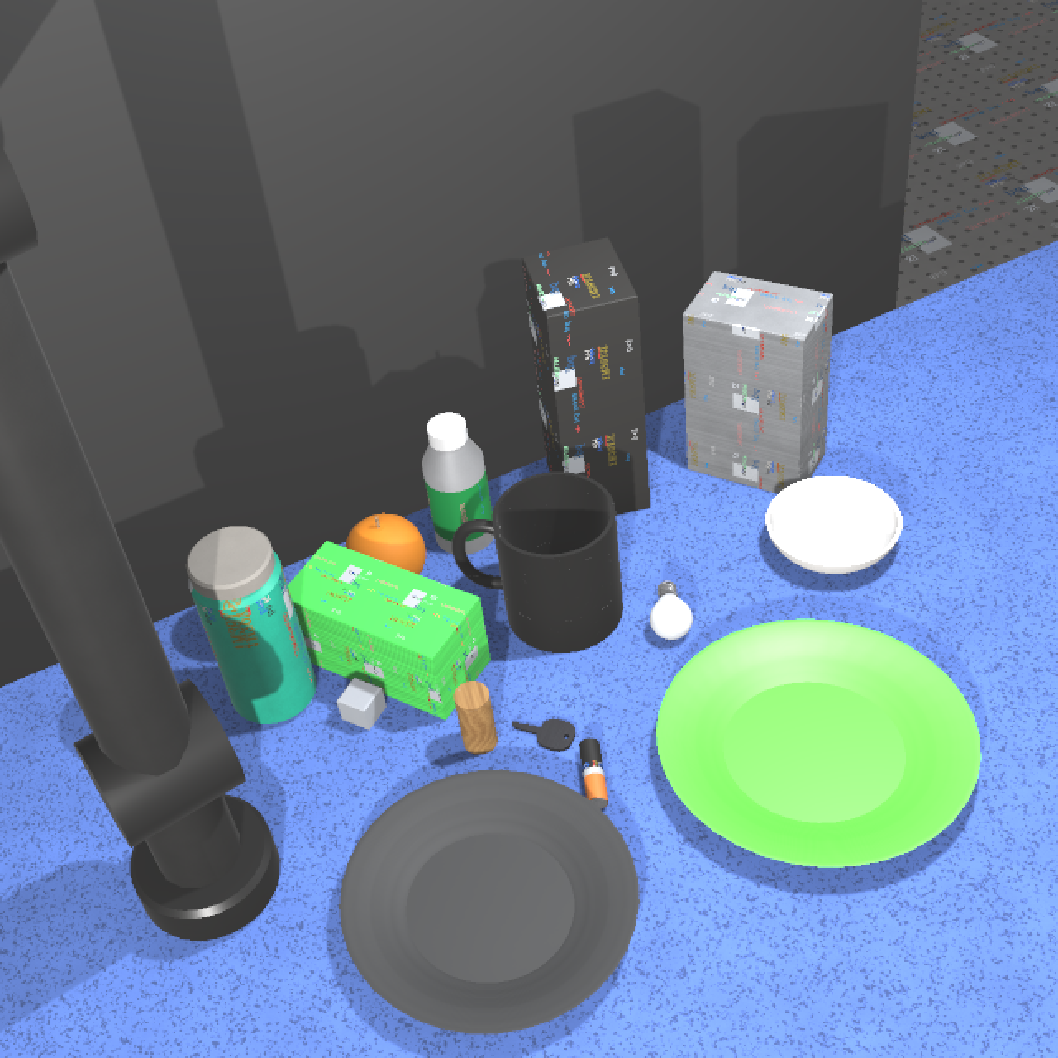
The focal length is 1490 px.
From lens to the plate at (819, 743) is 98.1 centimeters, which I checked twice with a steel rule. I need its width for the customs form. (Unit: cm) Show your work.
Distance from the camera = 98.1 cm, as given
Edges: (657, 724), (979, 760)
Size in pixels = sqrt((979 - 657)^2 + (760 - 724)^2) = 324 px
Actual size = distance from the camera * size in pixels / focal length = 98.1 * 324 / 1490 = 21.3 cm
